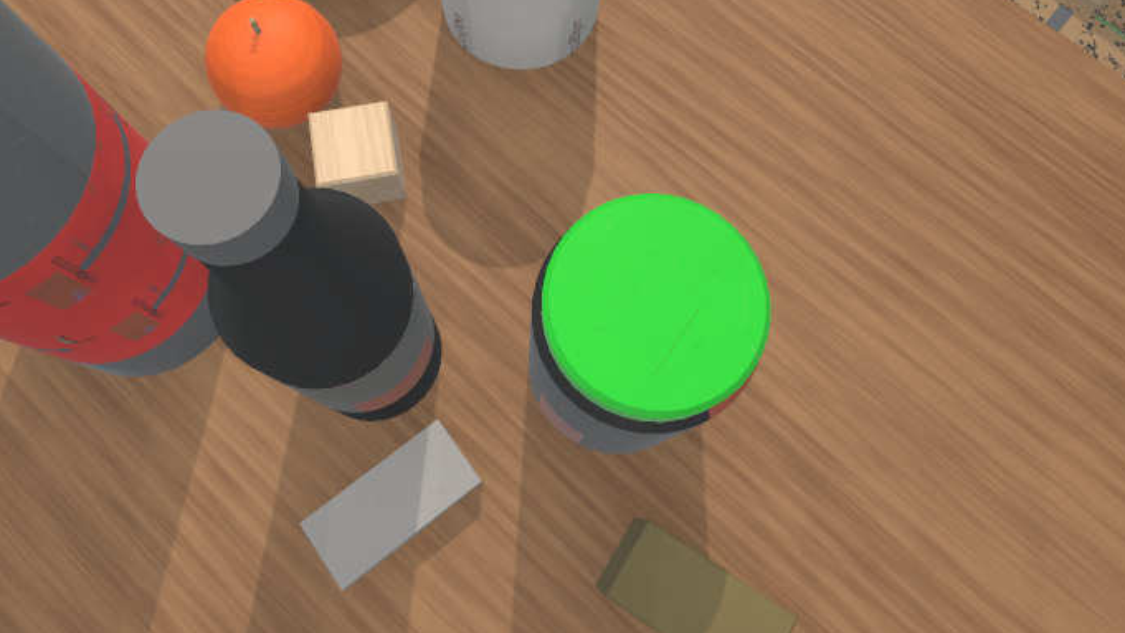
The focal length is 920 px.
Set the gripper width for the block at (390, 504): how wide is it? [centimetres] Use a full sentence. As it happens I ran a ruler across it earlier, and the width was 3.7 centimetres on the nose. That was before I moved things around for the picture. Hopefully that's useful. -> The physical width of the block at (390, 504) comes out to 3.7 cm.
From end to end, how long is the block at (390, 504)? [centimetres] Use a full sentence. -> The overall length of the block at (390, 504) works out to 8 cm.
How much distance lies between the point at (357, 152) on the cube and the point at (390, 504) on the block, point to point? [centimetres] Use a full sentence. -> The Euclidean distance from the point at (357, 152) on the cube to the point at (390, 504) on the block measures 17.6 cm.
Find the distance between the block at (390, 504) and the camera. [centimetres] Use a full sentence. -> The distance from the camera to the block at (390, 504) is 44.2 cm.
